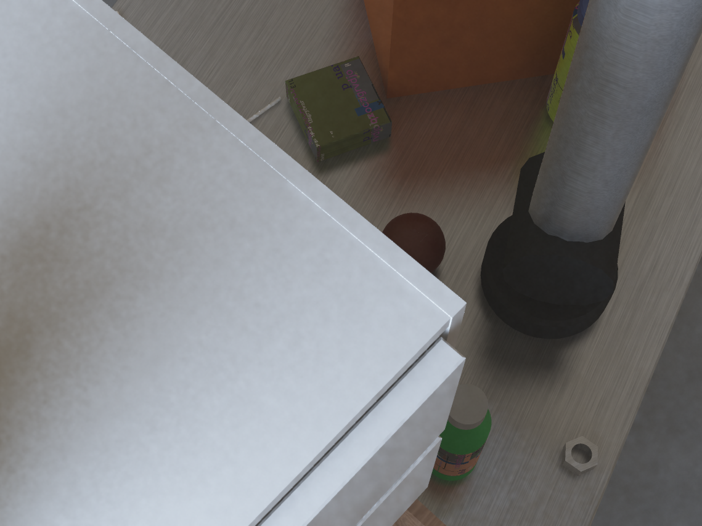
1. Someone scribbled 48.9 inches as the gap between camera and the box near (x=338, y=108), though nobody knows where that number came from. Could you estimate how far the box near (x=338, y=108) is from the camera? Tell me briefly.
The box near (x=338, y=108) is at a depth of 39.8 inches.
